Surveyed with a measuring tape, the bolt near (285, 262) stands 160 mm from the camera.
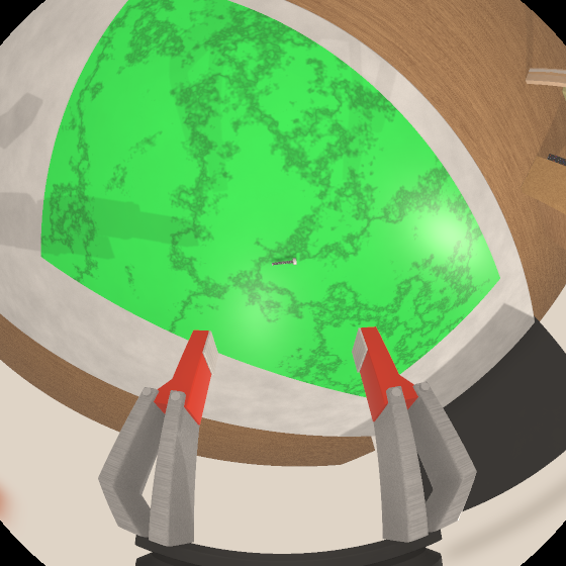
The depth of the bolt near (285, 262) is 160 mm.
